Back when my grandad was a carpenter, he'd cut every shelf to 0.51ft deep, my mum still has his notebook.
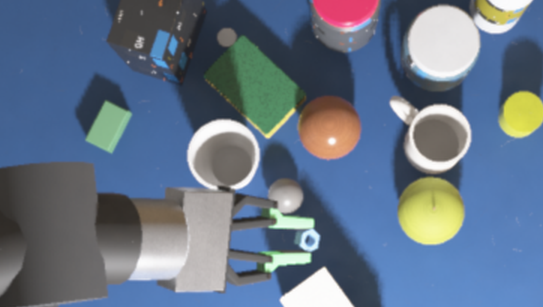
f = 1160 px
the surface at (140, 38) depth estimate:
4ft.
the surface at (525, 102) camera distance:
4ft.
